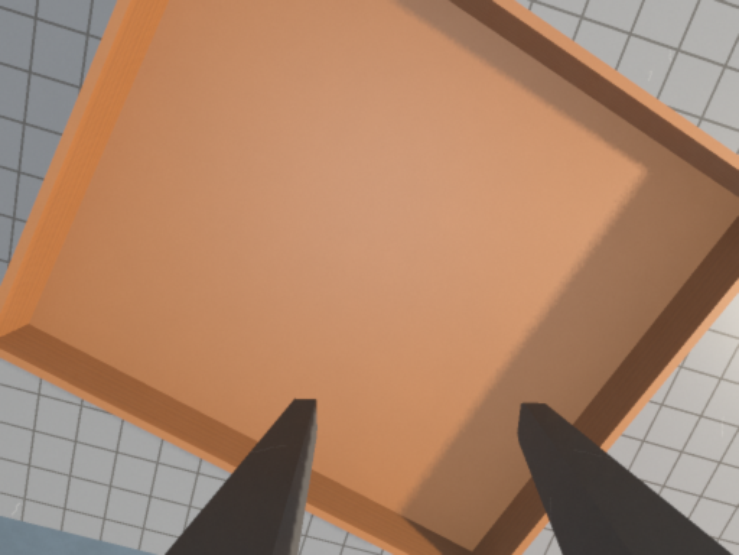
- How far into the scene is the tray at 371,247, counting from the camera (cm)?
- 23.6cm
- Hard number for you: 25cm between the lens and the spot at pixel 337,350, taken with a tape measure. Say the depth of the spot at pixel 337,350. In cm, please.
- 25cm
